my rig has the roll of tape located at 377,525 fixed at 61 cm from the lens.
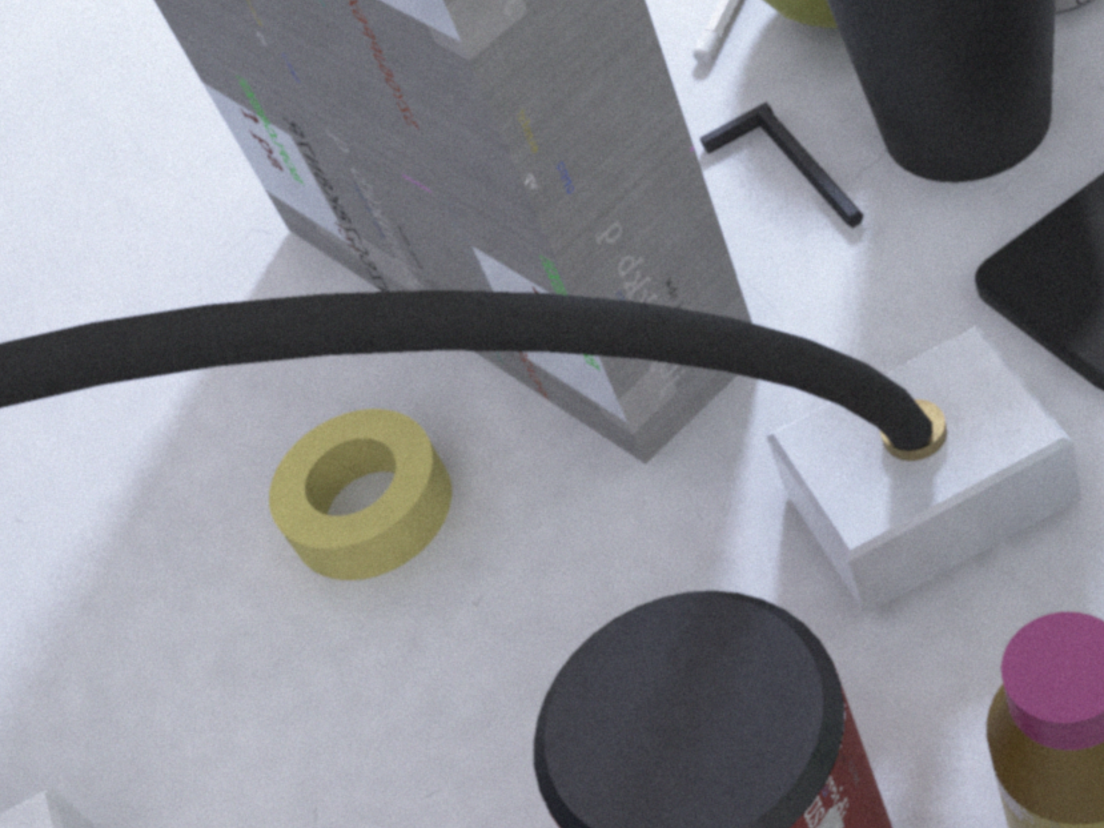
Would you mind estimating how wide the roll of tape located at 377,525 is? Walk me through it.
Depth = 61.0 cm, as given
Opposite edges: (290, 545), (432, 443)
Apparent size = sqrt((432 - 290)^2 + (545 - 443)^2) = 175 px
Focal length: about 1890 px
Real size = depth * apparent size / focal length = 61.0 * 175 / 1890 = 5.6 cm
